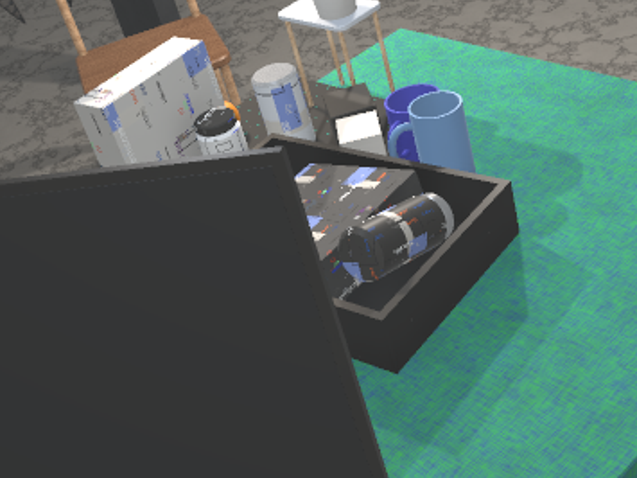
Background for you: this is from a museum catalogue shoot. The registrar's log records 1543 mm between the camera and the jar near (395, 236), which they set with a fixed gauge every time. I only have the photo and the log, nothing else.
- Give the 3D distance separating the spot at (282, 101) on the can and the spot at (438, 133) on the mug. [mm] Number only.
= 373
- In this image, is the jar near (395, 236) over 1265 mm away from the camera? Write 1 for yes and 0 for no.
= 1
